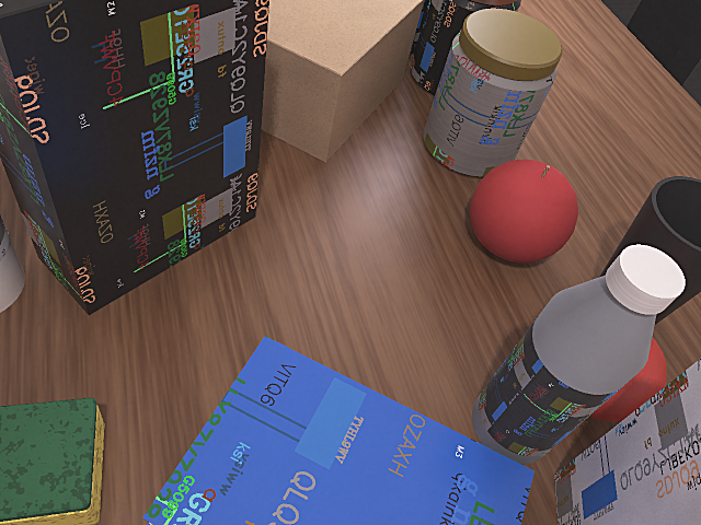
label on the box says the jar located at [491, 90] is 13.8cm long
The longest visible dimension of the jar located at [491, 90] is 13.8cm.
